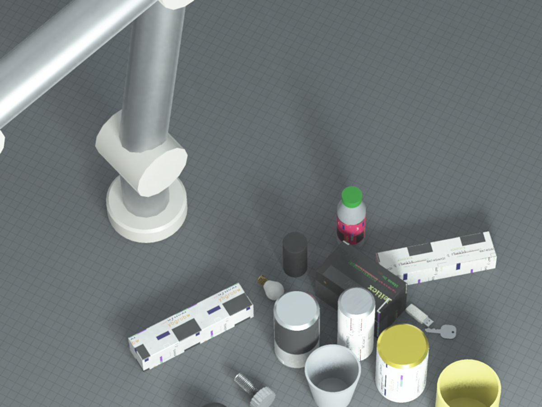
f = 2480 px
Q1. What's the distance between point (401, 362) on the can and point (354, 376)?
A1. 0.09 metres

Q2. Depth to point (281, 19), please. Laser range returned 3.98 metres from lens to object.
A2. 3.98 metres

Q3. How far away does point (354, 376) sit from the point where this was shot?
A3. 3.58 metres

